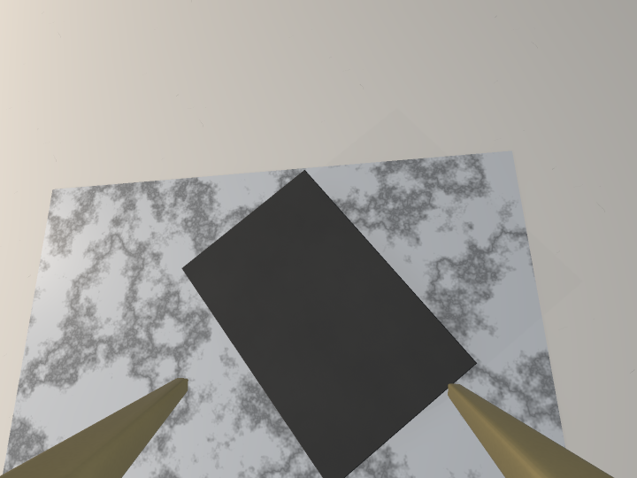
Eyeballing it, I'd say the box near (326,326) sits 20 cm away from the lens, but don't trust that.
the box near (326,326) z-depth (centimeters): 27.4
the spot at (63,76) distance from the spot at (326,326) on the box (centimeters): 48.8
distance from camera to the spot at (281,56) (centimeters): 42.5
